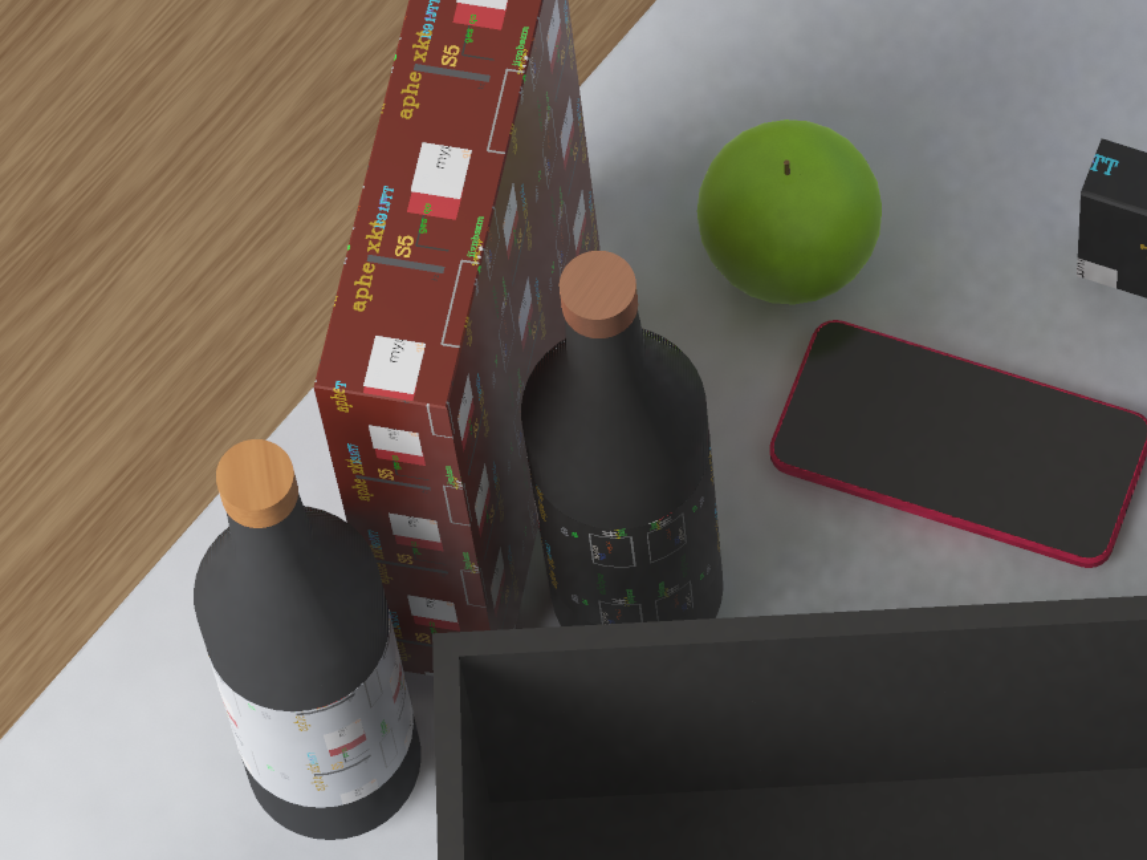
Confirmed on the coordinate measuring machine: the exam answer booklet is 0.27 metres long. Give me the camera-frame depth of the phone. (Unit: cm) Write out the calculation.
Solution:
Actual span: about 15.8 cm
Opposite edges: (792, 389), (1131, 496)
Span in the image = sqrt((1131 - 792)^2 + (496 - 389)^2) = 355 px
Focal length: about 5550 px
Distance from the camera = focal length * actual span / span in the image = 5550 * 15.8 / 355 = 247.0 cm
